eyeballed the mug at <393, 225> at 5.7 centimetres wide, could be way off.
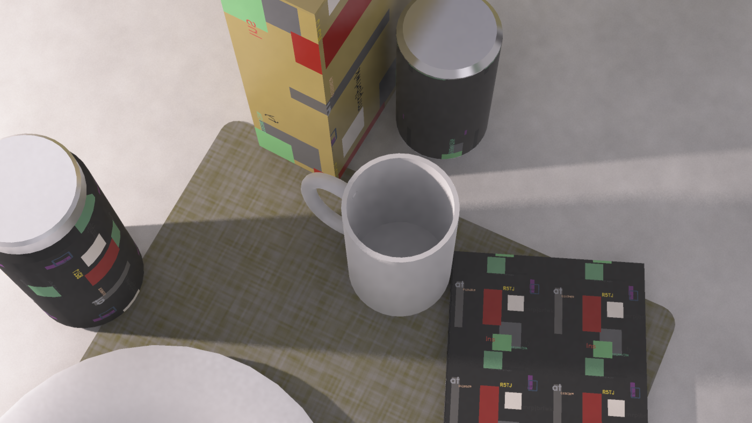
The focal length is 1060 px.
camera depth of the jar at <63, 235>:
58.1 centimetres
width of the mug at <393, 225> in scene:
7.6 centimetres
